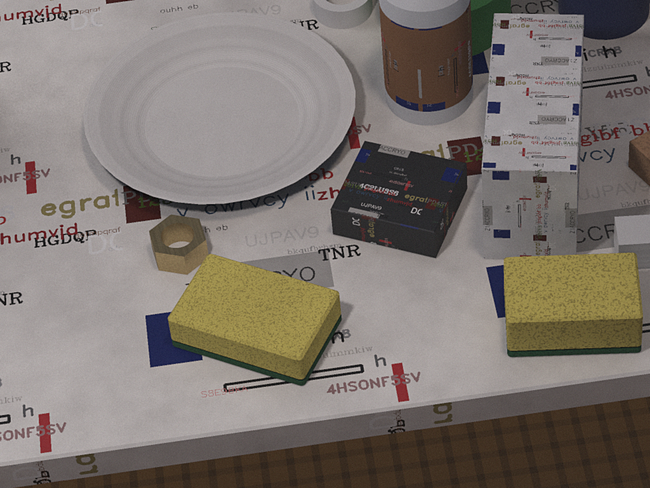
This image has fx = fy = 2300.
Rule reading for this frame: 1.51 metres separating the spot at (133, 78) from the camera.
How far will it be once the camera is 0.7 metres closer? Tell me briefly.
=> That would be 0.81 metres.
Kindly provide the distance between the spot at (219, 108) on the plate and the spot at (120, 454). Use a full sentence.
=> From the spot at (219, 108) on the plate to the spot at (120, 454) it is 0.27 metres.
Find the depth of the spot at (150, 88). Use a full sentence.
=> Measured from the camera, the spot at (150, 88) is 1.51 metres away.
